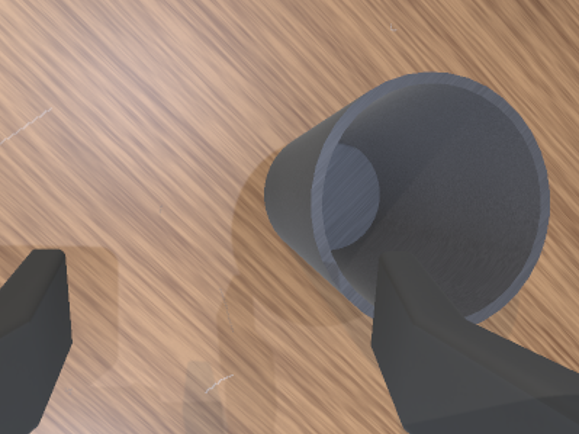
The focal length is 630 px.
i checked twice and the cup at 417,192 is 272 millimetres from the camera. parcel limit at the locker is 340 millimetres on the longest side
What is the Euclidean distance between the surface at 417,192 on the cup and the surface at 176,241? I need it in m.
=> 0.105 metres
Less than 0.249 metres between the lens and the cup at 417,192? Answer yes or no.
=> no
